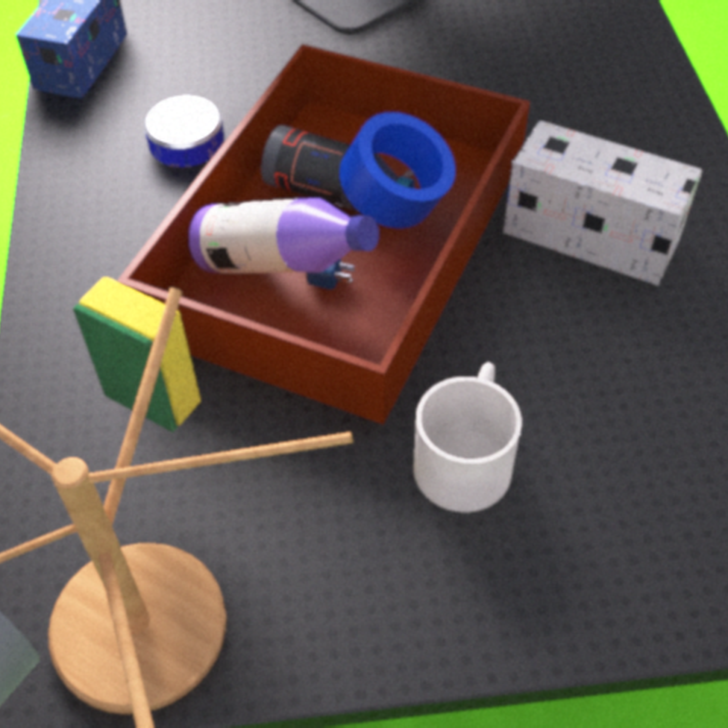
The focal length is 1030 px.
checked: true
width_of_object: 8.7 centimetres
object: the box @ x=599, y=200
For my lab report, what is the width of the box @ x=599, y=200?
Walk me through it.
Physical size ≈ 8.7 cm, as given
There's nothing to calculate: the width is 8.7 cm.
